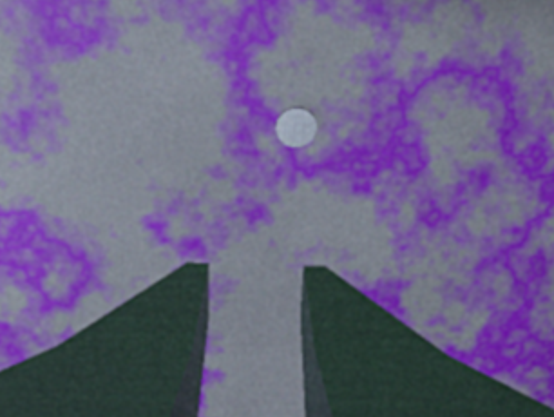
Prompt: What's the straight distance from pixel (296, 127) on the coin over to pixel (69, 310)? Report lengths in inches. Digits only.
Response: 6

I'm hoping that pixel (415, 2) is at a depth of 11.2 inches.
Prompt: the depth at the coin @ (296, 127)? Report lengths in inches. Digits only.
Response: 12.9

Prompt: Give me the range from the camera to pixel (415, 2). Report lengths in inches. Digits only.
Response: 12.1

